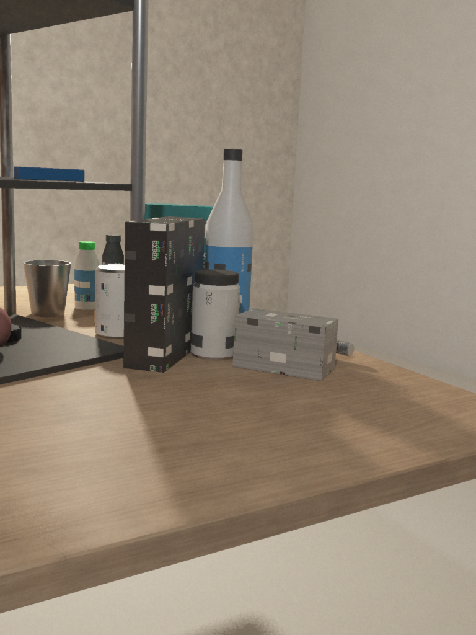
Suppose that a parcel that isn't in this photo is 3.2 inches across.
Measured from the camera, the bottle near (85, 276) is 49.7 inches away.
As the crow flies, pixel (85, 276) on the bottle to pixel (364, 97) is 138.8 inches.
